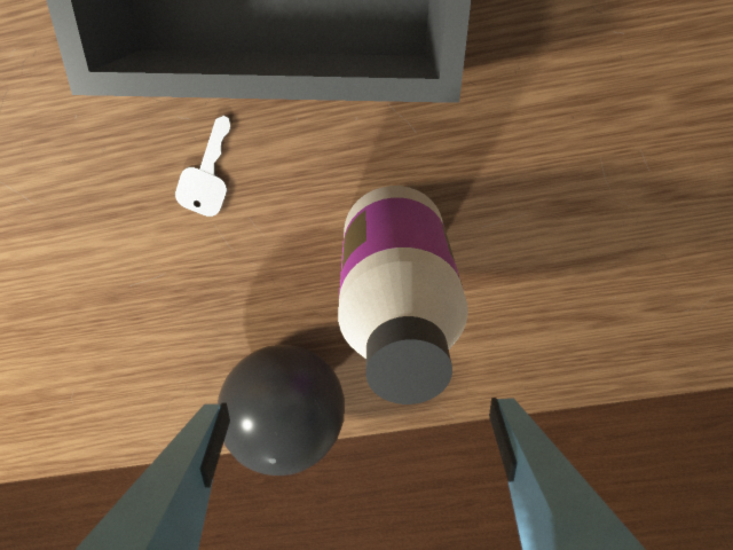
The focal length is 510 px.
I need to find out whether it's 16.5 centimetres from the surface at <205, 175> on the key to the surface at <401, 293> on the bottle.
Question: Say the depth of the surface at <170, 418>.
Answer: around 34.1 centimetres

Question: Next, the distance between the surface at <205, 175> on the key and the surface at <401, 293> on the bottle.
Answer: around 12.2 centimetres

